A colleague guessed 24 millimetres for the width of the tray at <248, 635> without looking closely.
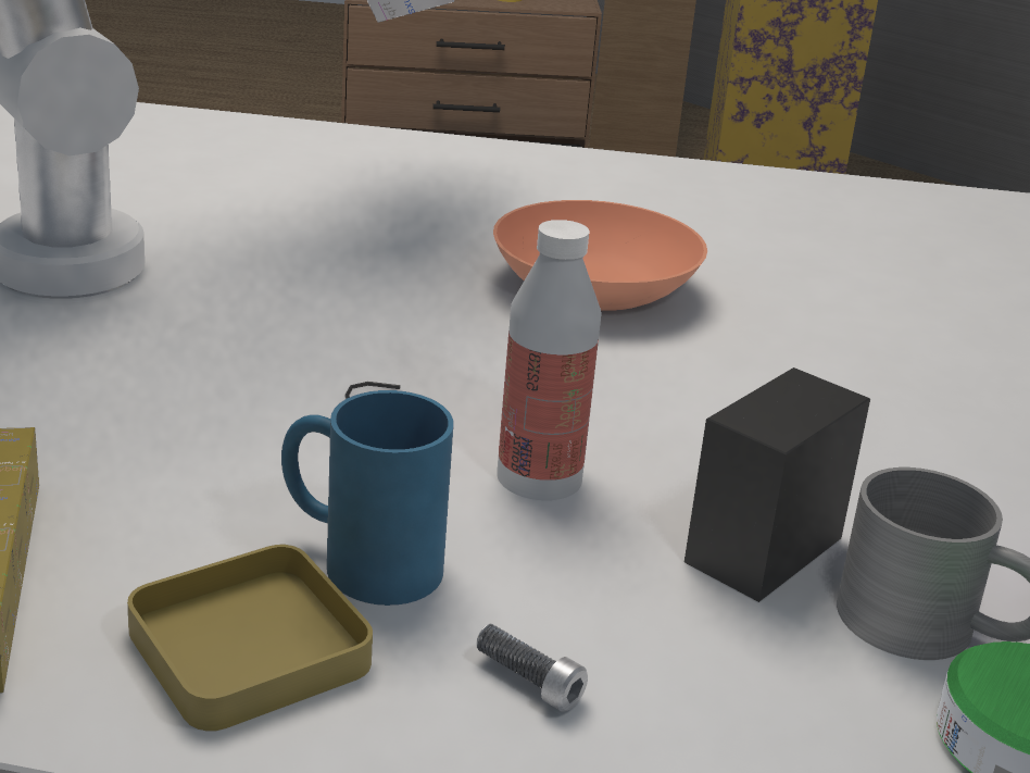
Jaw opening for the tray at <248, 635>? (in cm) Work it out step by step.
Depth ≈ 73.5 cm
Opposite edges: (151, 669), (345, 597)
Size in pixels = √((345 − 151)² + (669 − 597)²) = 207 px
Focal length ≈ 1410 px
Real size = depth × size in pixels ÷ focal length = 73.5 × 207 ÷ 1410 = 10.8 cm
